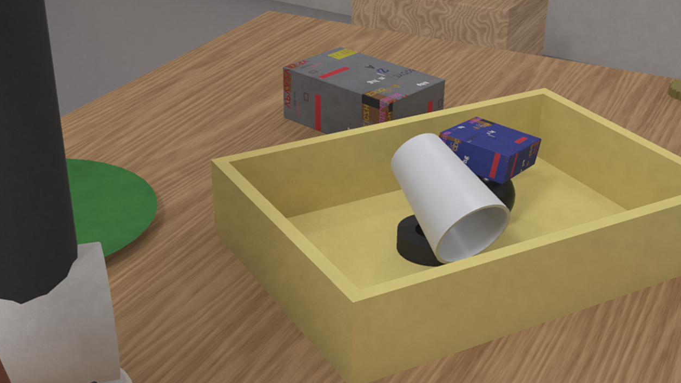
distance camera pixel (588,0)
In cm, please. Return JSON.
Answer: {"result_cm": 327}
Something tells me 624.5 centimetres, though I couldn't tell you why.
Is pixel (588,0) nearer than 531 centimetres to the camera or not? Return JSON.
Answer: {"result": true}
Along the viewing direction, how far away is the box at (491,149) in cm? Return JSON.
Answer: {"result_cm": 88.4}
